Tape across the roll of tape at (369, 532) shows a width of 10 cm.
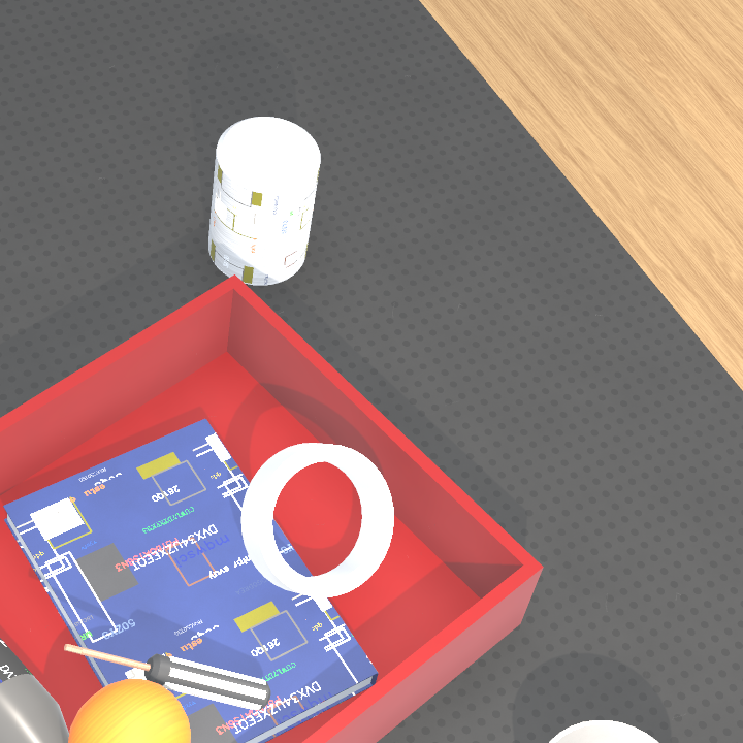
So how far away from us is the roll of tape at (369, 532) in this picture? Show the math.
Actual size = 10.0 cm (from the question)
Endpoints: (241, 520), (393, 520)
Size in pixels = 393 - 241 = 152 px
Focal length: about 1800 px
Distance from the camera = focal length * actual size / size in pixels = 1800 * 10.0 / 152 = 118.4 cm
